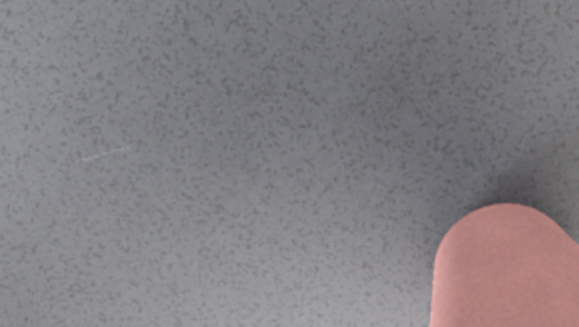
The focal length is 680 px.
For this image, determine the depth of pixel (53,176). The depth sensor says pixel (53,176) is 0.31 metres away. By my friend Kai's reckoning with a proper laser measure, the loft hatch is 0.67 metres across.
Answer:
0.31 metres
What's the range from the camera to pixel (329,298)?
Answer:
0.308 metres
